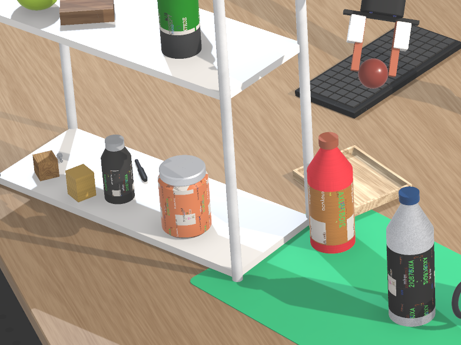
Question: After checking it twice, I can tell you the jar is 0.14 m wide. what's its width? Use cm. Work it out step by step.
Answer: True size ≈ 14.0 cm (as stated)
There's nothing to calculate: the width is 14.0 cm.
